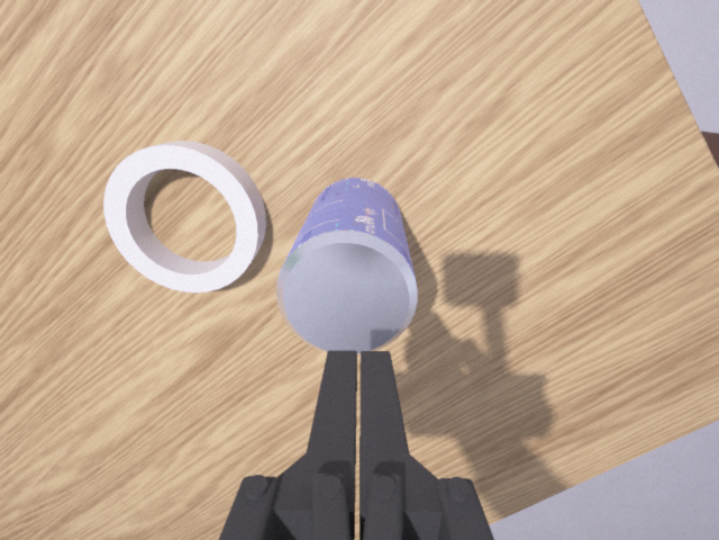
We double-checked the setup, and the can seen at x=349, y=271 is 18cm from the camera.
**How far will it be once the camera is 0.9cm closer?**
It works out to 17.1cm.

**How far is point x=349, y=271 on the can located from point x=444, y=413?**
I get 25.3cm.

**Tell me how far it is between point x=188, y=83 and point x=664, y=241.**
I get 36.2cm.

